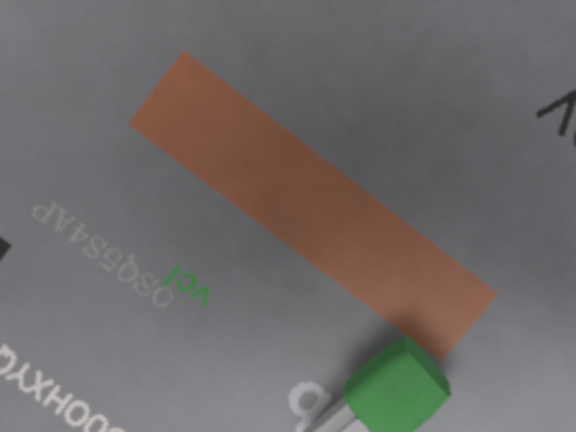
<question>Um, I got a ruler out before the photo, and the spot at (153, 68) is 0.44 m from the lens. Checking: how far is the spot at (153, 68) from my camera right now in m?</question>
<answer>0.44 m</answer>
